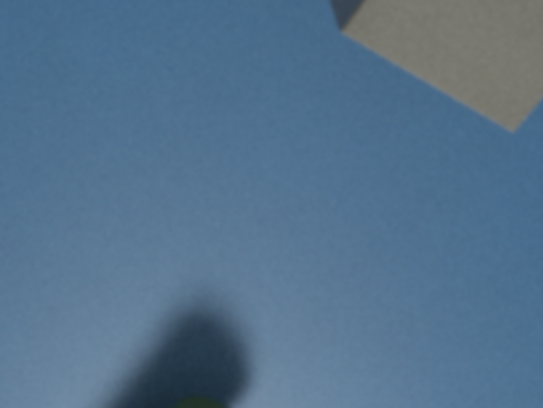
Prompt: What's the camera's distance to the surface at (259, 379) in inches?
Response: 9.5

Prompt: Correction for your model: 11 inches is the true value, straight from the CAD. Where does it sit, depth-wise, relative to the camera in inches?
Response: 11

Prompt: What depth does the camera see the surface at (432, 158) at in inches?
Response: 9.9

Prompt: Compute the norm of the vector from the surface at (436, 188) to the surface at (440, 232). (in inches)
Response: 0.4

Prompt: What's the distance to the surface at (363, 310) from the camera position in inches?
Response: 10.7

